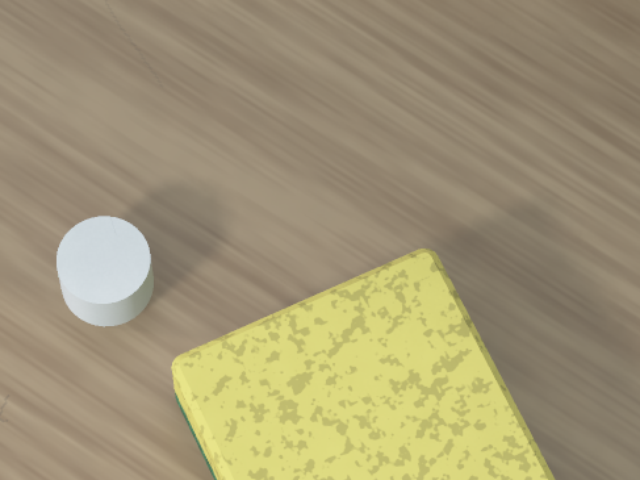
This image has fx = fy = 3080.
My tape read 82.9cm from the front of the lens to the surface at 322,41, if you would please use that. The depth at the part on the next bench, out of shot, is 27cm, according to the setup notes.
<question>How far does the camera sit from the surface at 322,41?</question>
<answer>82.9cm</answer>
